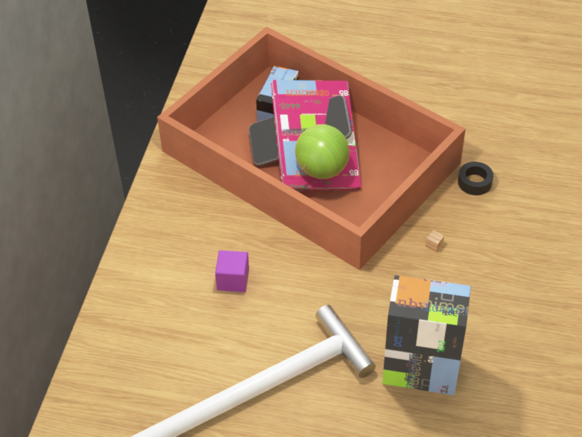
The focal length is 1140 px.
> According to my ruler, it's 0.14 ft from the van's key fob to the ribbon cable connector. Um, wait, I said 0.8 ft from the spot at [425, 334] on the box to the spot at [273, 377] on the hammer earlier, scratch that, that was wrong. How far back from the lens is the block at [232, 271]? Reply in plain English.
It's roughly 5.2 ft from the lens.
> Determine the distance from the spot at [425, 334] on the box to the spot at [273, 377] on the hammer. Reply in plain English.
Estimated: 0.7 ft.
